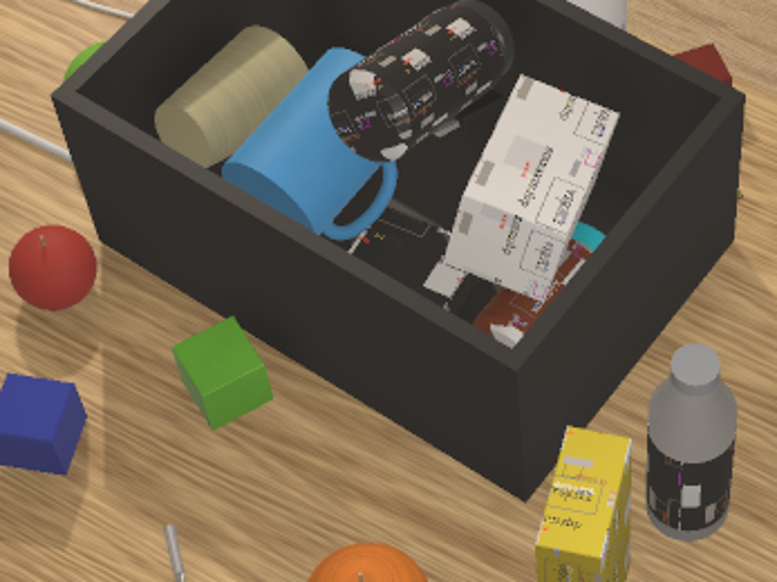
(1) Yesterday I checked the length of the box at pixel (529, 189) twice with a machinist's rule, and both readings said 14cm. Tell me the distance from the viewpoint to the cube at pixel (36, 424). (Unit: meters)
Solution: The camera is 1.5 m from the cube at pixel (36, 424).
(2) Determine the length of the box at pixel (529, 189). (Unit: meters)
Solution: 0.14 m end to end.
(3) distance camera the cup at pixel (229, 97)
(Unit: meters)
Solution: The depth is 1.56 m.
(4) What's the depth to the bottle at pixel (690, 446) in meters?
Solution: Depth: 1.39 m.
